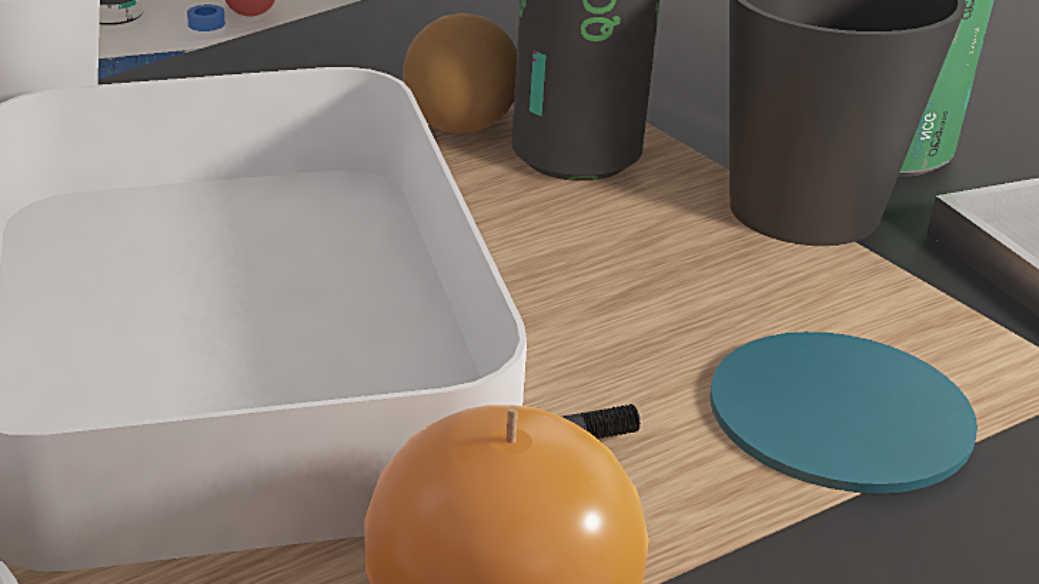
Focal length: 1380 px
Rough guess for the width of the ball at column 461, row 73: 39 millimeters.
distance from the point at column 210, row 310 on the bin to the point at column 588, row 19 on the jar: 203 millimeters.
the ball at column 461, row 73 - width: 52 millimeters.
